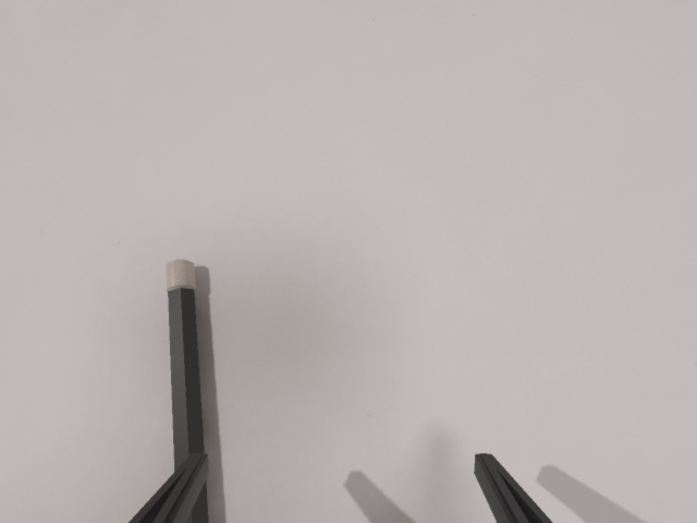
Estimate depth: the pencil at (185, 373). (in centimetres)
12.6
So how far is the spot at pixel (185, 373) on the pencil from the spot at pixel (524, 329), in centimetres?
10.2
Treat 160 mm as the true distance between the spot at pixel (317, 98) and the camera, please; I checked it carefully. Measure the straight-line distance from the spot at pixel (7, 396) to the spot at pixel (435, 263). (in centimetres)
15.9
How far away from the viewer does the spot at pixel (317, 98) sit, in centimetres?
16
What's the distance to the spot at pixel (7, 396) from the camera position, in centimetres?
14.7
